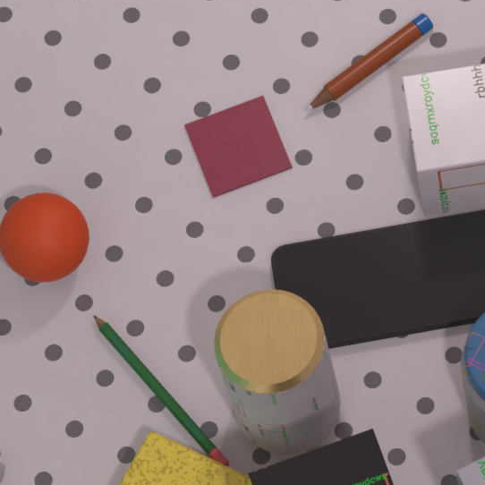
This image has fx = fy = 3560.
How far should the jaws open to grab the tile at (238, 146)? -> 0.05 metres
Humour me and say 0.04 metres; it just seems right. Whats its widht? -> 0.05 metres
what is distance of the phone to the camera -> 2.26 metres
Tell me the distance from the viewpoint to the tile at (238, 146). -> 2.3 metres
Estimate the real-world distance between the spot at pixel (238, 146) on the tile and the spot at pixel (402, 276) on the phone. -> 0.14 metres
